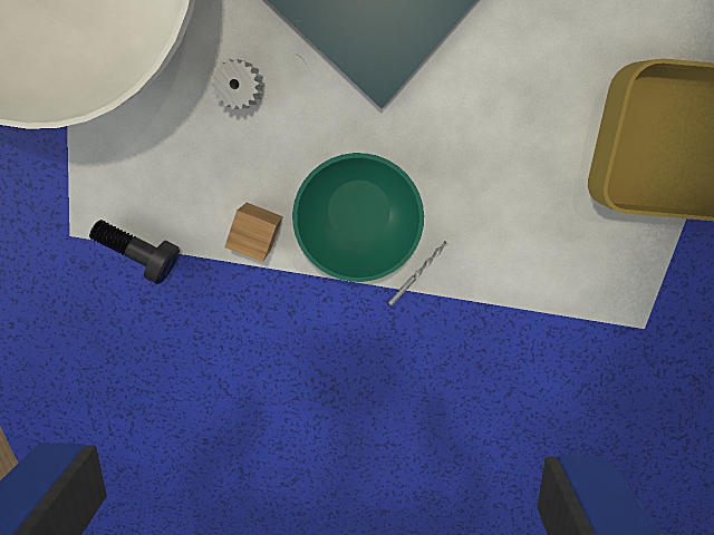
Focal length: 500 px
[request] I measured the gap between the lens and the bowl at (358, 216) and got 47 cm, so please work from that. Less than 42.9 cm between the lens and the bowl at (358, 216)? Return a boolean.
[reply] False
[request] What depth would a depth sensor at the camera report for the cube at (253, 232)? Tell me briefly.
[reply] The depth at the cube at (253, 232) is 44.5 cm.
